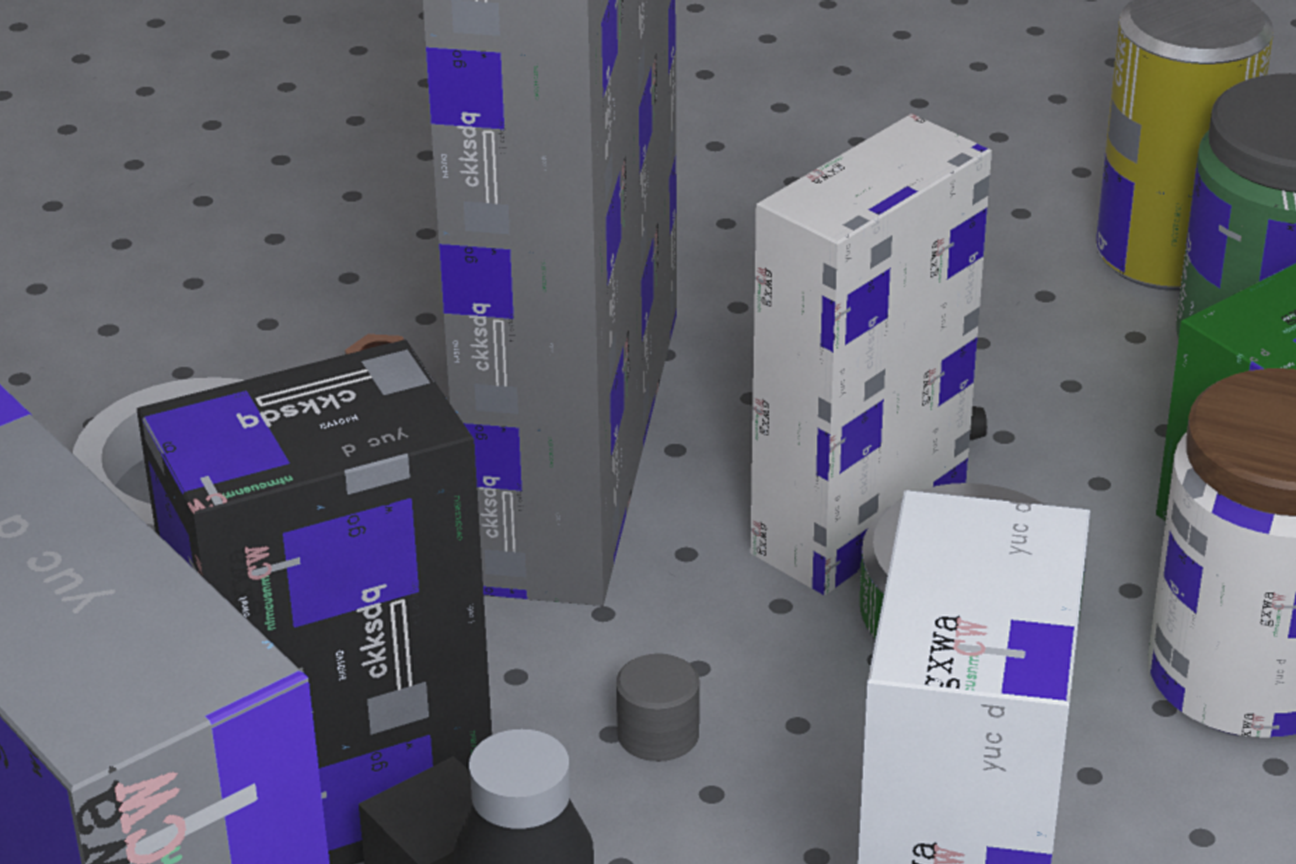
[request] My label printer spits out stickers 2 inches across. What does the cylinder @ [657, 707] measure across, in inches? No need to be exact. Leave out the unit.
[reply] 1
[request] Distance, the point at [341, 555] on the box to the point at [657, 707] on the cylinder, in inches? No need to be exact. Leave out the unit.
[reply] 6
